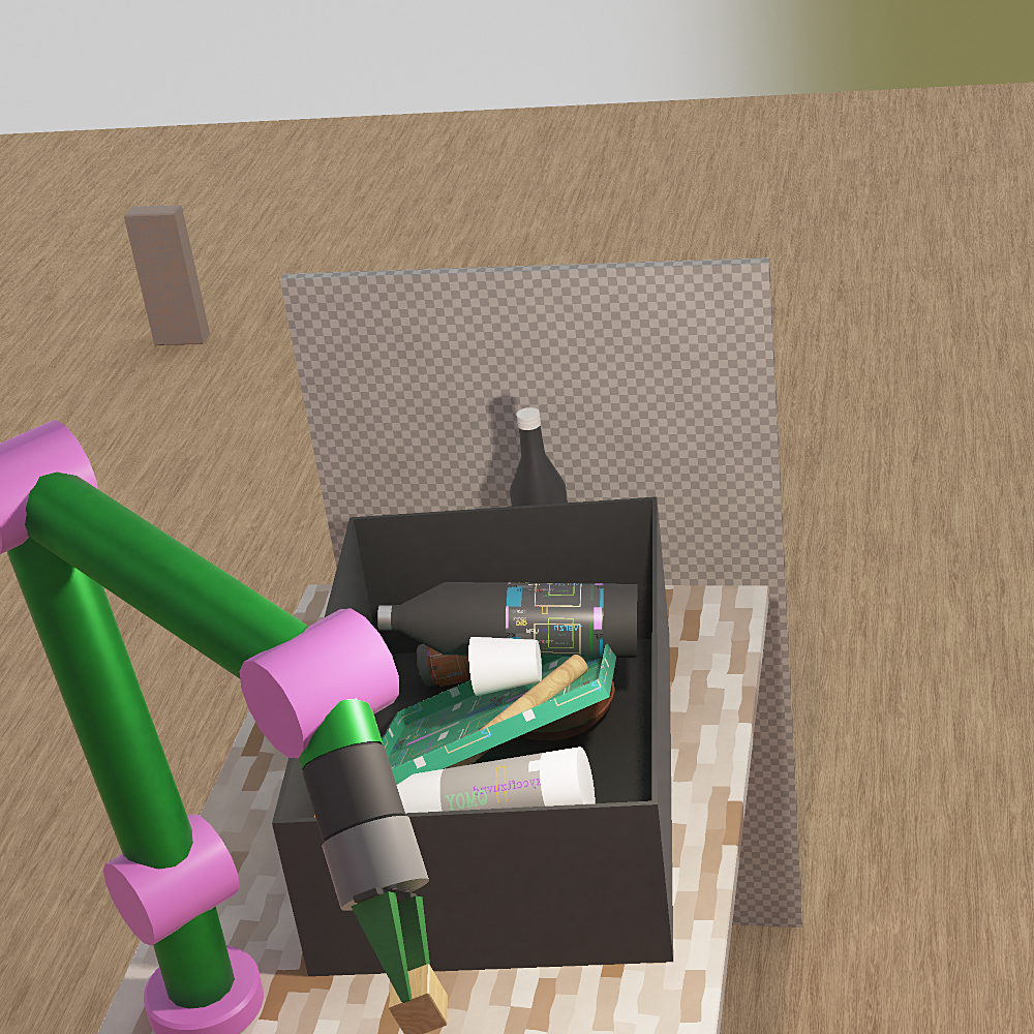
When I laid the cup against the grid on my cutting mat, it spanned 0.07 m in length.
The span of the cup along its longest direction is 0.07 m.
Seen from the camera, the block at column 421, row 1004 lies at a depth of 1.34 m.
